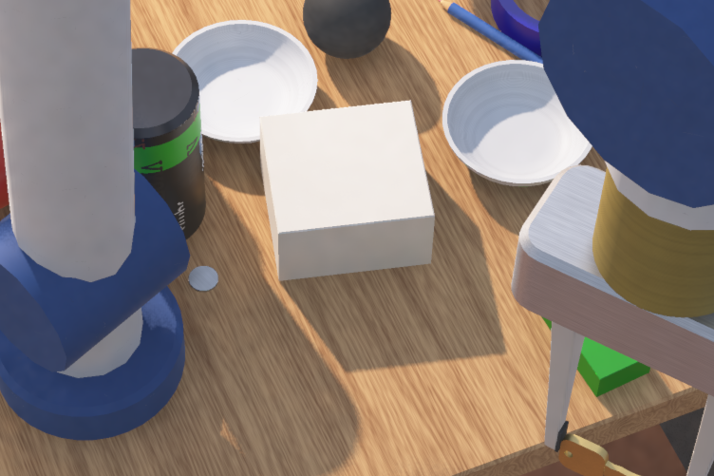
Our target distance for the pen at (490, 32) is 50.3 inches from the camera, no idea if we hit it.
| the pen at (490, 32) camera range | 59.1 inches. |
